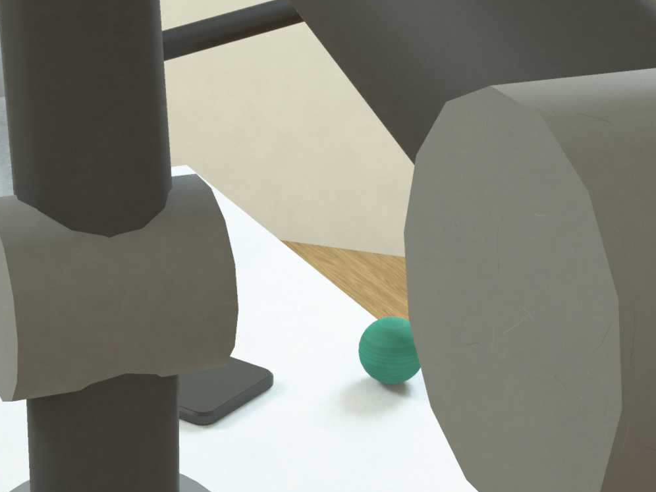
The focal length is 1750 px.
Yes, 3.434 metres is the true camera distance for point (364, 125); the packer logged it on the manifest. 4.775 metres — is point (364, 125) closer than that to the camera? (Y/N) Y
